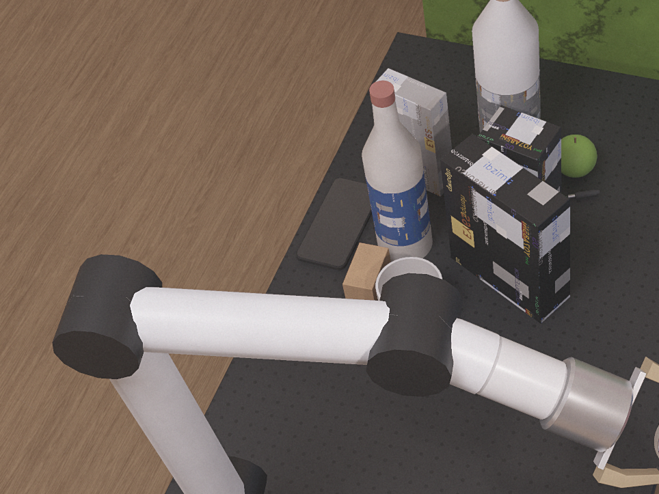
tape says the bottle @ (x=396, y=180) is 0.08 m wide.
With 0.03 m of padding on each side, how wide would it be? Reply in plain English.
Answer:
That comes to 0.14 m.
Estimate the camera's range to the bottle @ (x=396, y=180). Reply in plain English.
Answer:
The depth is 1.87 m.
